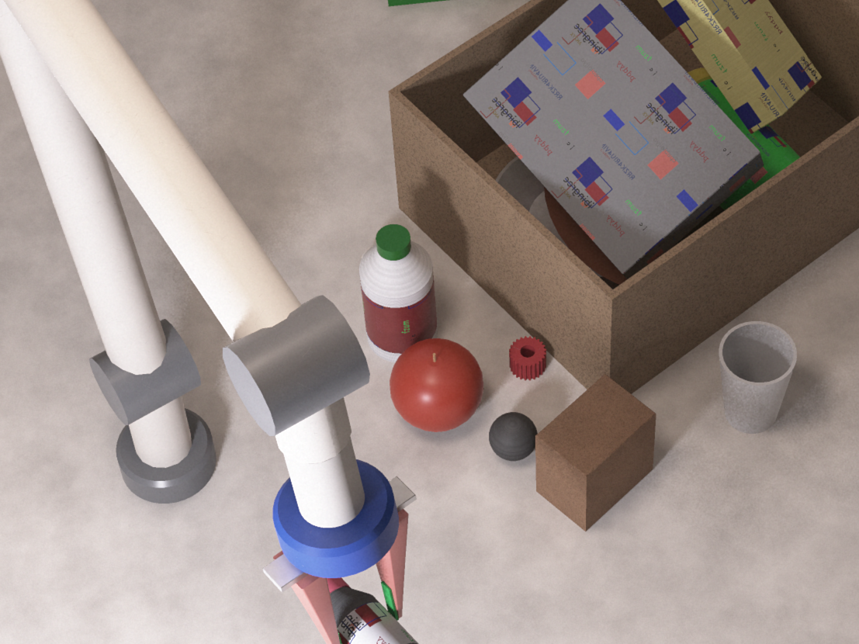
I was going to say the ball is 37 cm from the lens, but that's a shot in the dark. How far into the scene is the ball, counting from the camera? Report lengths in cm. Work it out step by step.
Physical span ≈ 4.0 cm
Edge pixels: (489, 436), (535, 436)
Apparent span = 535 − 489 = 46 px
Focal length ≈ 2390 px
Depth = focal length × physical span ÷ apparent span = 2390 × 4.0 ÷ 46 = 207.8 cm
